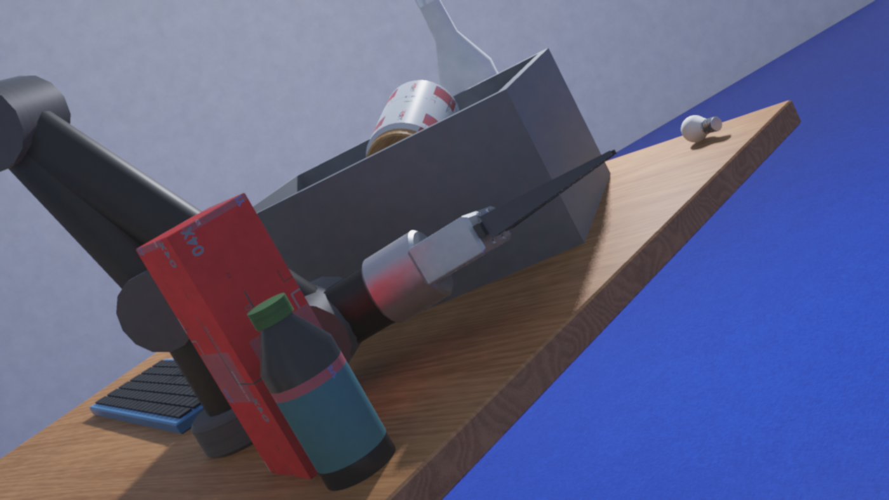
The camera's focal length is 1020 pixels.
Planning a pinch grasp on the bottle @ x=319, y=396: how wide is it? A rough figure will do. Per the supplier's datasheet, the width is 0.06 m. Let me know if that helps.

0.06 m

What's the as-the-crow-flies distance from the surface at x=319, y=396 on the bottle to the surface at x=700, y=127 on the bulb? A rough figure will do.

~0.67 m

